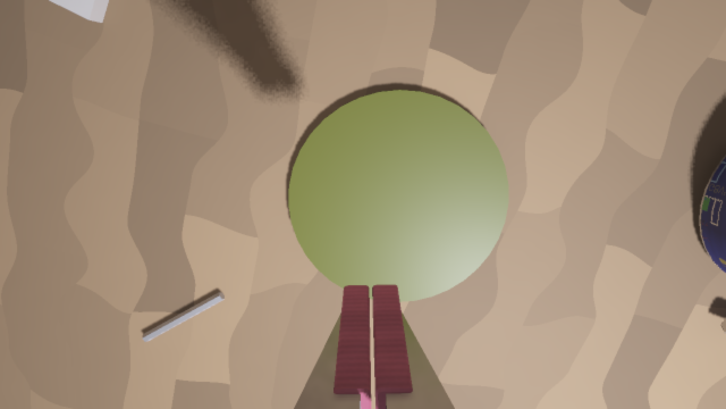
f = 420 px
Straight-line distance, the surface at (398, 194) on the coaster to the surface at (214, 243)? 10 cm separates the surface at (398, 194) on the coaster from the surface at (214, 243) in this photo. 10 cm.
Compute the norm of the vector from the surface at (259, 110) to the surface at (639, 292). 22.1 cm.
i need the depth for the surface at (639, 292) 22.4 cm.
